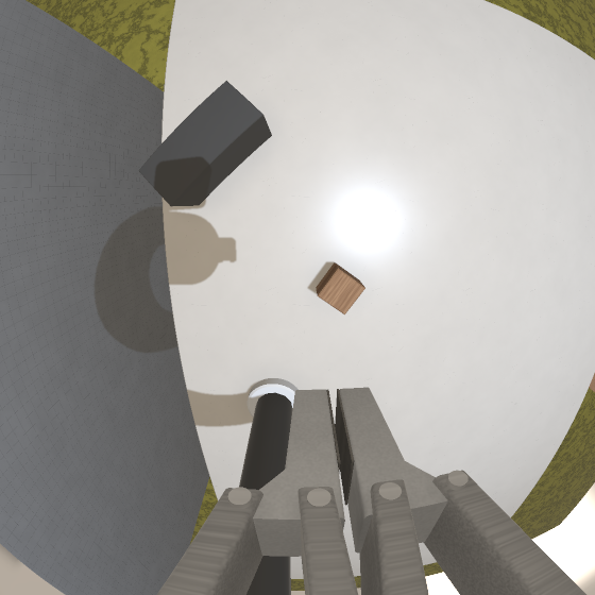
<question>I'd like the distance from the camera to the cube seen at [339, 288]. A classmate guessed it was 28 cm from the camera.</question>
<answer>Roughly 37.1 cm.</answer>
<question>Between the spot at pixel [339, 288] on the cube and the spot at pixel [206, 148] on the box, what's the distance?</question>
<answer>Looks like 22.9 cm.</answer>
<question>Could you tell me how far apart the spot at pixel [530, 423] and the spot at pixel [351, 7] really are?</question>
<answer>About 90.3 cm.</answer>
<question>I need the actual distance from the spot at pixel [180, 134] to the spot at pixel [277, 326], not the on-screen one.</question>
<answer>The distance is about 29.2 cm.</answer>
